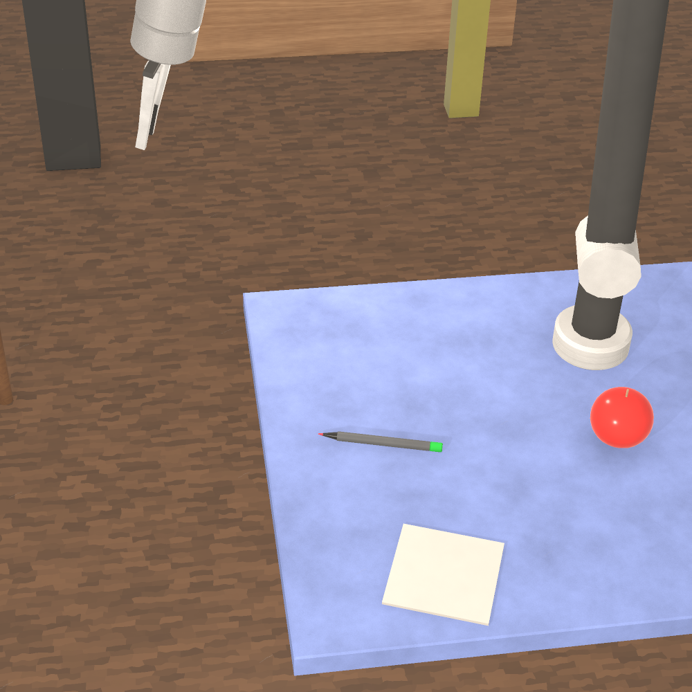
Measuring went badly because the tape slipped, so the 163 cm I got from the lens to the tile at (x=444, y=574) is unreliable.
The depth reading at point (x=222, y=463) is 240 cm.
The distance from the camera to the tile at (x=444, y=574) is 141 cm.
